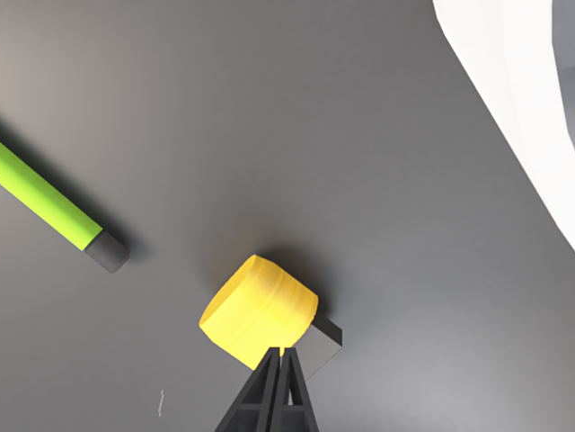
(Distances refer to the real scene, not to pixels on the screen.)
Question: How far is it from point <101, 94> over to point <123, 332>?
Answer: 8 cm

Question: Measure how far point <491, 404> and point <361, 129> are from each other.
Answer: 11 cm

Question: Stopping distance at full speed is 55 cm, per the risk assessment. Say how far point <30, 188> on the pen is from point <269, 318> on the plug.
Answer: 8 cm

